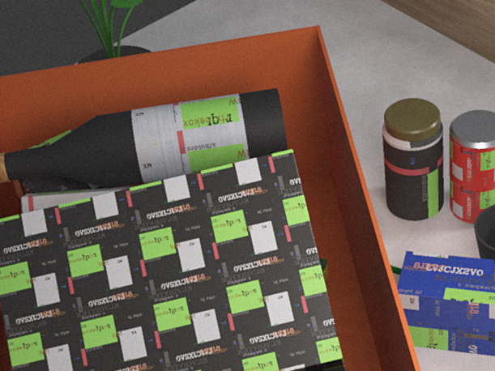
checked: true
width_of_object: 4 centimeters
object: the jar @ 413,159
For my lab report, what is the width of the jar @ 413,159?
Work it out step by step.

Actual span = 4.0 cm (as stated)
Answer: 4.0 cm
